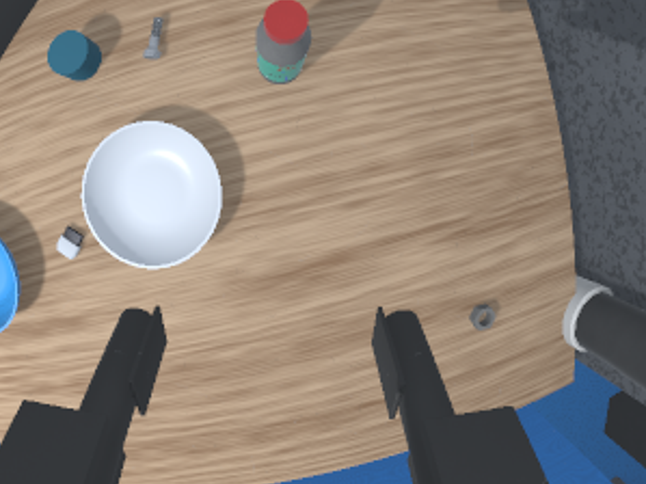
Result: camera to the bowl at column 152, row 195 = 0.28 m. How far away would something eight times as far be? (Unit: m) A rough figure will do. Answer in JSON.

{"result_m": 2.24}

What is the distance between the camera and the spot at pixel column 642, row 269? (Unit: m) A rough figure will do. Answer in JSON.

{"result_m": 0.29}

